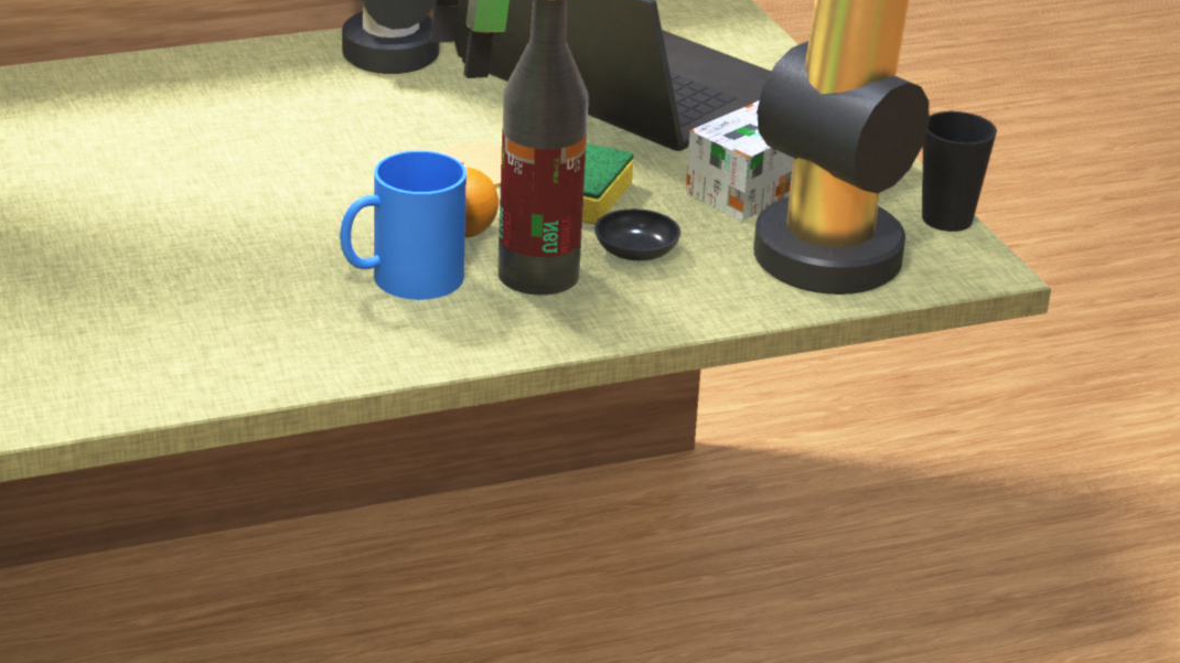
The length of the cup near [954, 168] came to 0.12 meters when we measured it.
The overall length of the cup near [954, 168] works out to 0.12 meters.
